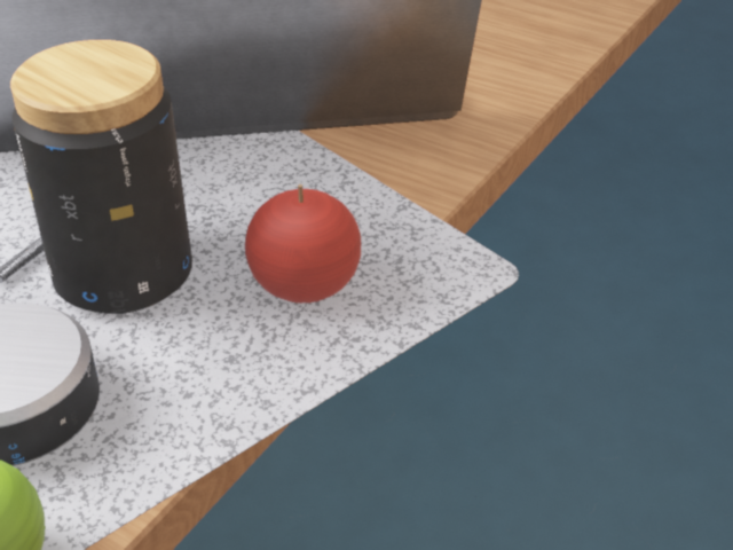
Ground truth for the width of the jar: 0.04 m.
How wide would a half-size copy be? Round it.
0.02 m
